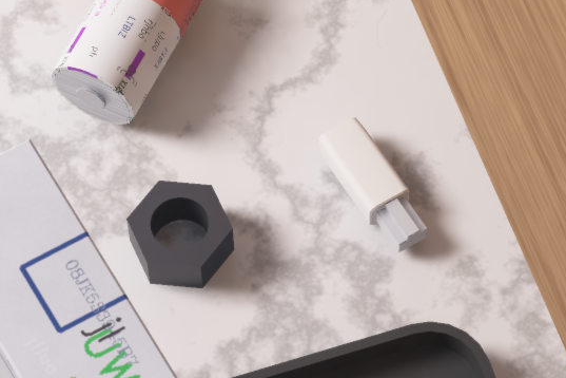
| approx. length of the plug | 51 millimetres |
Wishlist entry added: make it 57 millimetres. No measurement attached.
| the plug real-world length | 51 millimetres |
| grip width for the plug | 18 millimetres |
